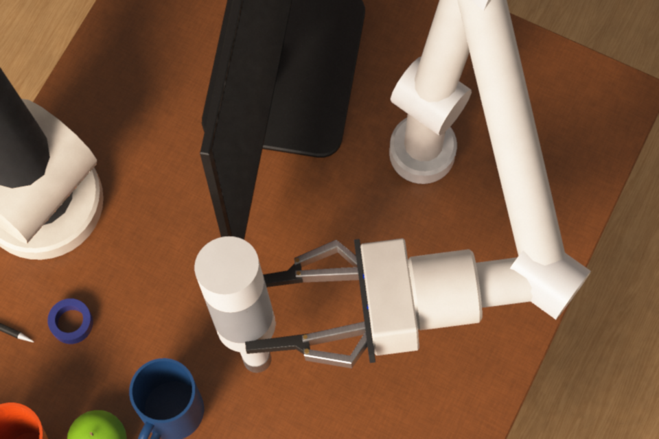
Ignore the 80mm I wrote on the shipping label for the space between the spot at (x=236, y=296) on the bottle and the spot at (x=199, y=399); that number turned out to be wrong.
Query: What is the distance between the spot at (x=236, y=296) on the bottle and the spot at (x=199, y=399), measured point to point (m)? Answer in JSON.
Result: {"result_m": 0.27}
